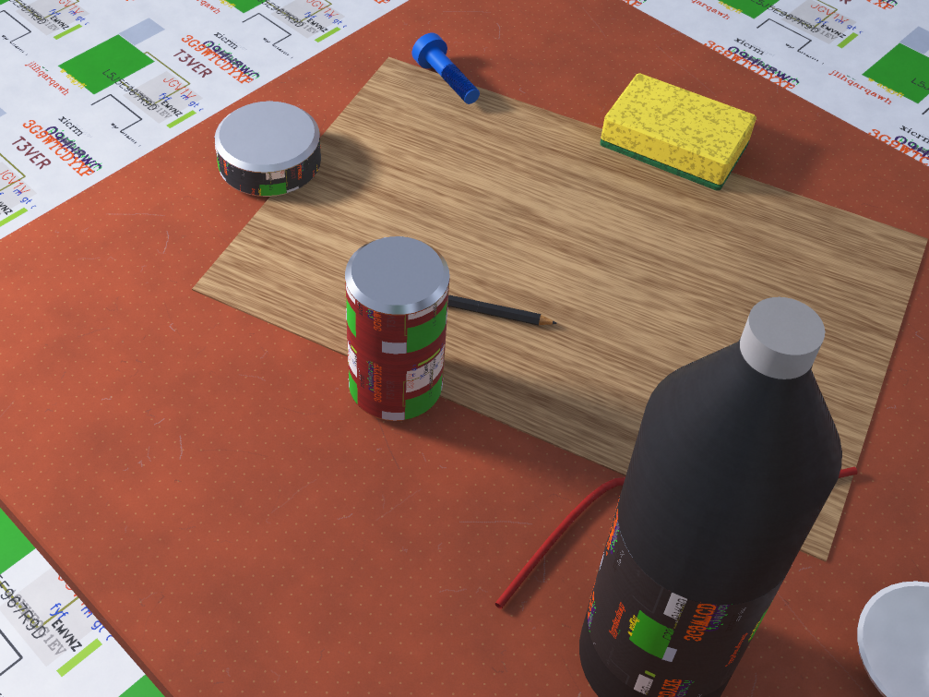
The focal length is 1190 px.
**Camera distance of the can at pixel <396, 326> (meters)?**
0.736 m

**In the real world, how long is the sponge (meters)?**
0.111 m

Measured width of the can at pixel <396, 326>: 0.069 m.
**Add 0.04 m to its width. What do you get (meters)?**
0.109 m

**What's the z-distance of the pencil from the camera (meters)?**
0.954 m

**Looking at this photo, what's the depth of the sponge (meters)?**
1.058 m

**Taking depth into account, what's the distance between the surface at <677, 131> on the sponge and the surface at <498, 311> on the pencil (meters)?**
0.253 m

